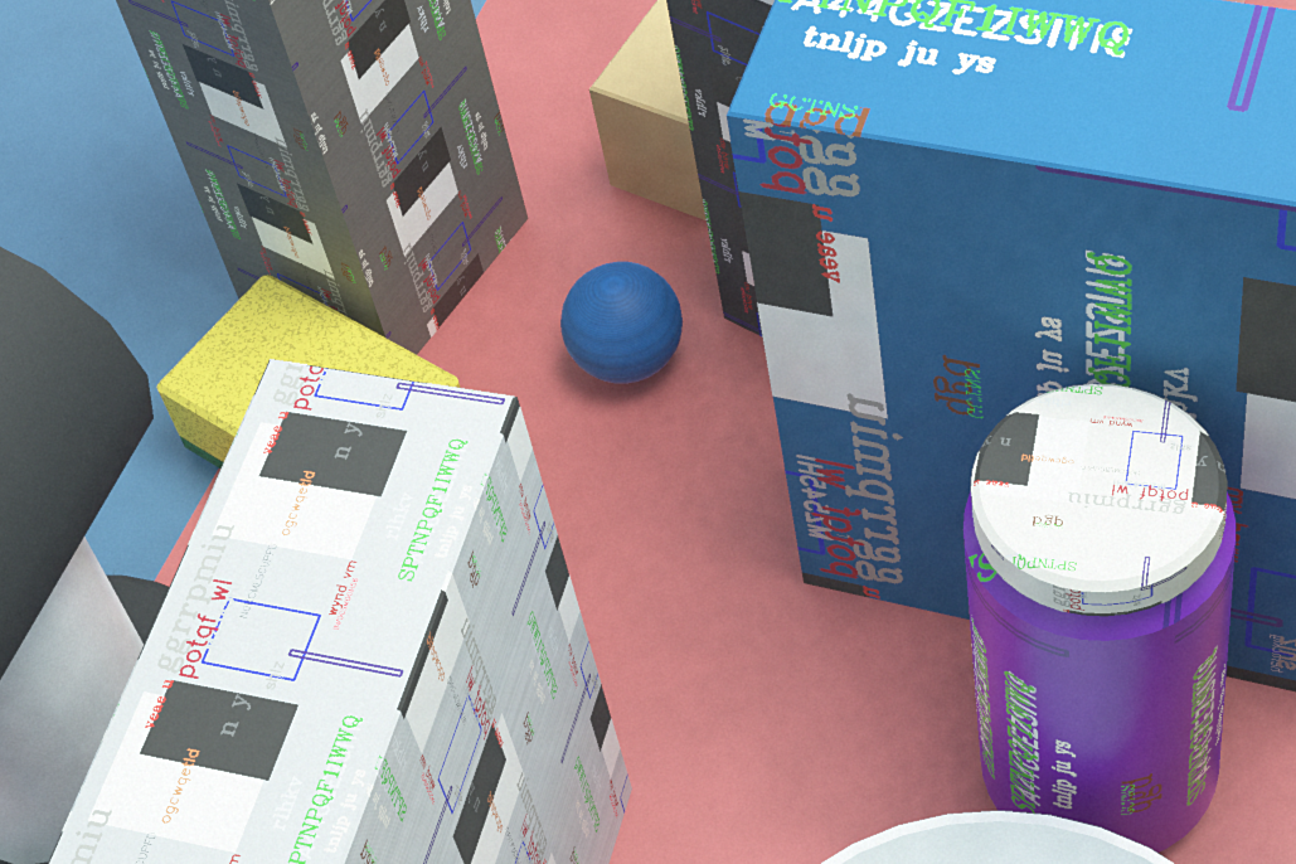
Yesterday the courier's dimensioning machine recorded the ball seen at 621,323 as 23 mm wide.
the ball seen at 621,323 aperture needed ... 23 mm.
